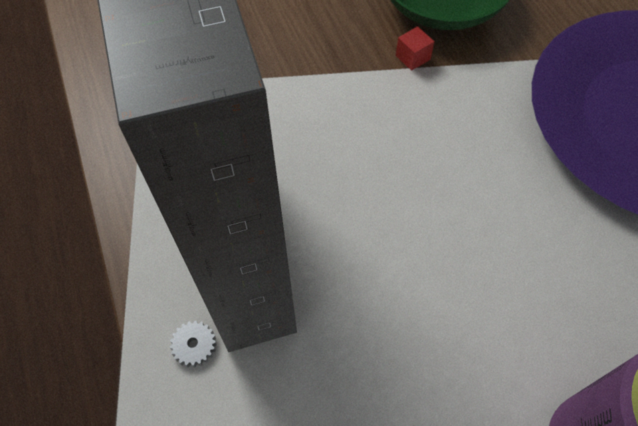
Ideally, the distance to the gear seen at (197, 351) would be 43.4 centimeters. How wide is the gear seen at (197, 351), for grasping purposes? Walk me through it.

Distance from the camera ~ 47.2 cm
Endpoints: (172, 344), (216, 344)
Apparent size = 216 - 172 = 44 px
Focal length ~ 610 px
Physical size = distance from the camera * apparent size / focal length = 47.2 * 44 / 610 = 3.4 cm
